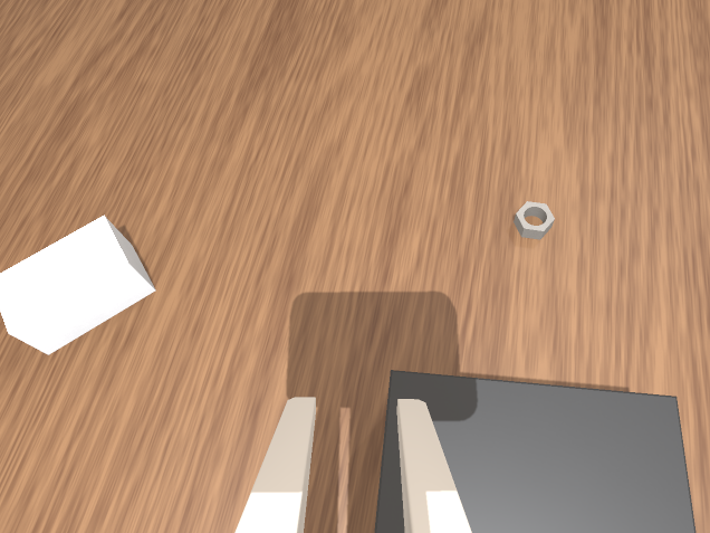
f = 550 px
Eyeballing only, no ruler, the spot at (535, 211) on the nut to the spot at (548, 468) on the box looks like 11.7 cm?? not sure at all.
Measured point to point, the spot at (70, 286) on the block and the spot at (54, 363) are 4.4 cm apart.
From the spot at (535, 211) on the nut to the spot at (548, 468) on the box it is 13.5 cm.
